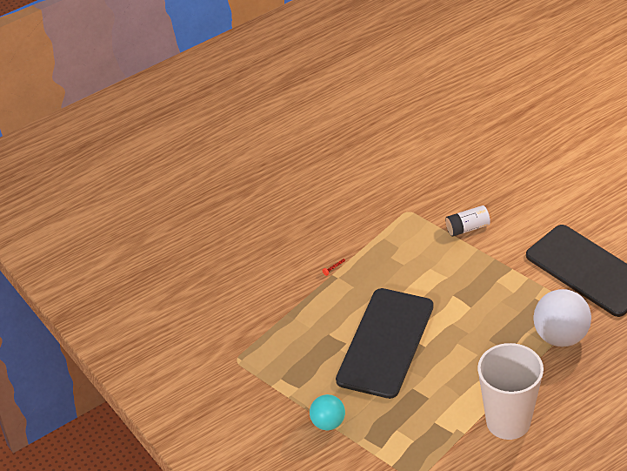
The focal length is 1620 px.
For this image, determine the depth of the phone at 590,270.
1.96m
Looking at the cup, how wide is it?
0.06m
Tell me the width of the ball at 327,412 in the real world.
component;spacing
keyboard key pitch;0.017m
0.04m
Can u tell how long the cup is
0.11m
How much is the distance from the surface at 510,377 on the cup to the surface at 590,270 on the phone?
0.23m
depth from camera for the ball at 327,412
1.78m
